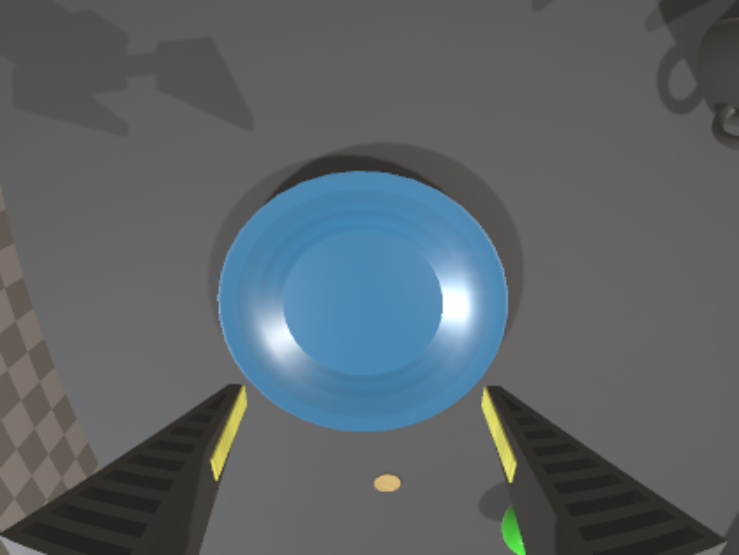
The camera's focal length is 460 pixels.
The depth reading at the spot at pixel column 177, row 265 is 32.3 centimeters.
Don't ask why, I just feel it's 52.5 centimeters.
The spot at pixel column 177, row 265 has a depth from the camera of 32.3 centimeters.
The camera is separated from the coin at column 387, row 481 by 39.9 centimeters.
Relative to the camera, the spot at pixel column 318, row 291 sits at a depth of 32.5 centimeters.
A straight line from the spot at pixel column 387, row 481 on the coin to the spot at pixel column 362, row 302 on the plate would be 18.7 centimeters long.
